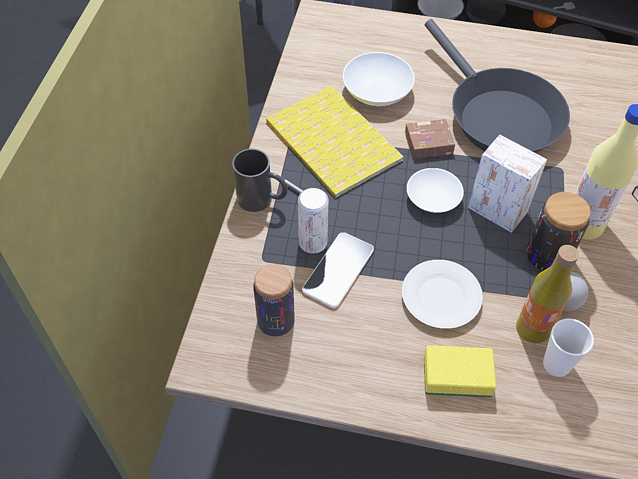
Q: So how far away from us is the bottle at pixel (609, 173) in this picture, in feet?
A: 4.3 ft
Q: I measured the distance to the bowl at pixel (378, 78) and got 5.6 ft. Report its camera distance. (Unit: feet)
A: 5.6 ft
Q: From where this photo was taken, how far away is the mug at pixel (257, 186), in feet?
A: 4.7 ft
